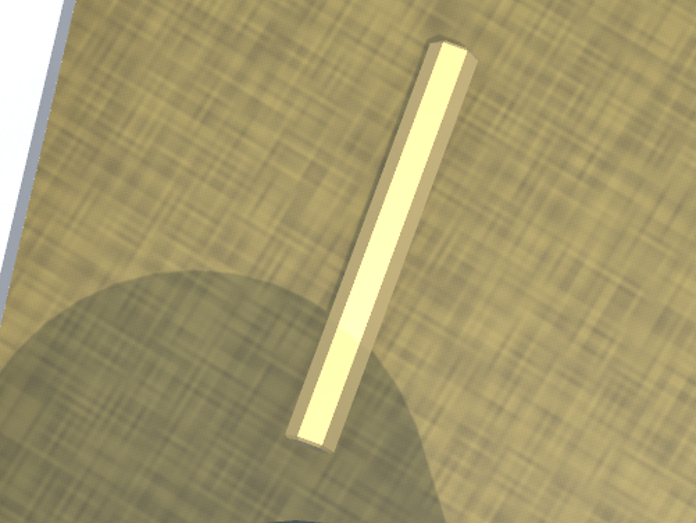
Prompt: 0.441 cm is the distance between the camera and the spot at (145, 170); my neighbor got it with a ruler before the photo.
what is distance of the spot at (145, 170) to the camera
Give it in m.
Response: Roughly 0.441 m. The 0.441 cm figure must have the wrong number or unit.

